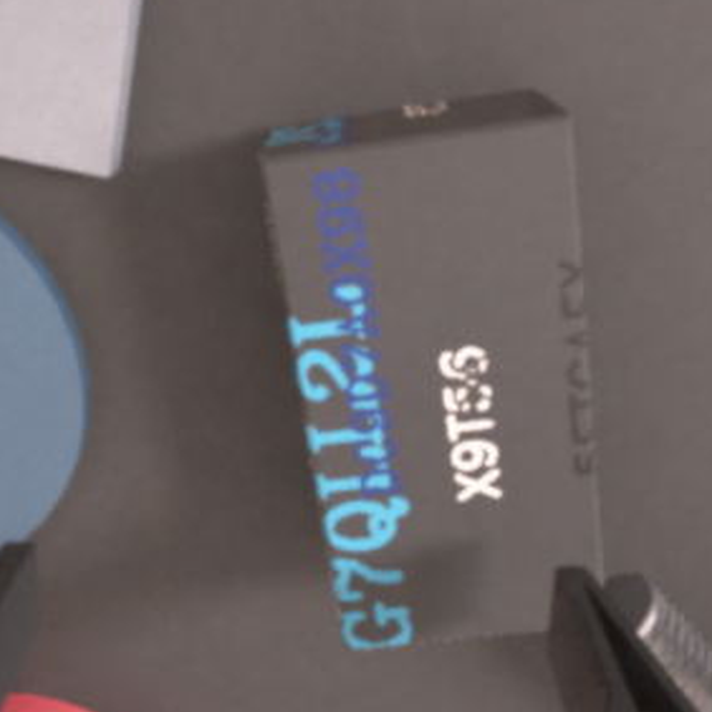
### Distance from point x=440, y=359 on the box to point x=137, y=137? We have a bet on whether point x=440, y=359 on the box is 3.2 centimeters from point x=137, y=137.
about 6.3 centimeters

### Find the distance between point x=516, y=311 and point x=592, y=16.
about 5 centimeters

